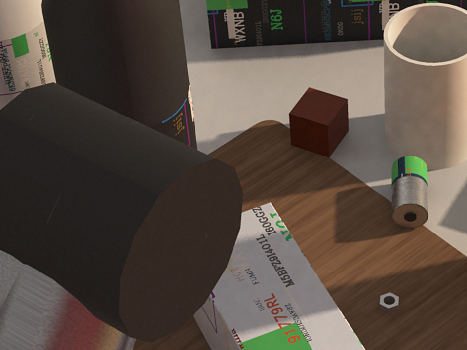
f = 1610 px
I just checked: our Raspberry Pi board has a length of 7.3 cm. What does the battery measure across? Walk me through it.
Depth ~ 117.1 cm
Edges: (392, 192), (427, 192)
Size in the image = 427 - 392 = 35 px
Actual size = depth * size in the image / focal length = 117.1 * 35 / 1610 = 2.5 cm
